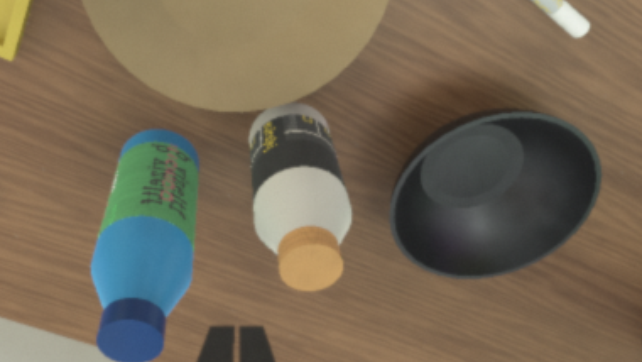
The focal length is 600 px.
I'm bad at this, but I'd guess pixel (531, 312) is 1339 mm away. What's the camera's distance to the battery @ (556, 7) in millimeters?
Looks like 340 mm.

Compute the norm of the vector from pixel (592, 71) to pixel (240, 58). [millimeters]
Somewhere around 210 mm.

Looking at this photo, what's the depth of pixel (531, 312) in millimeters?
Roughly 501 mm from the viewpoint.

